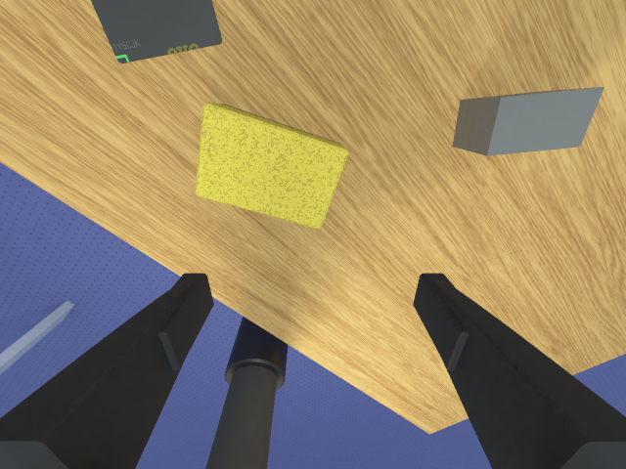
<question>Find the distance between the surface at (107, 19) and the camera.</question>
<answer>The surface at (107, 19) sits about 7 in away.</answer>
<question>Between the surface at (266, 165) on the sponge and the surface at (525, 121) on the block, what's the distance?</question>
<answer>Roughly 8 in.</answer>
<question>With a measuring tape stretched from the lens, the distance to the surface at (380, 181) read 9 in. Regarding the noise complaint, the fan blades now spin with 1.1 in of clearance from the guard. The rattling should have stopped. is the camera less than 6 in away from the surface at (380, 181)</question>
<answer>No.</answer>
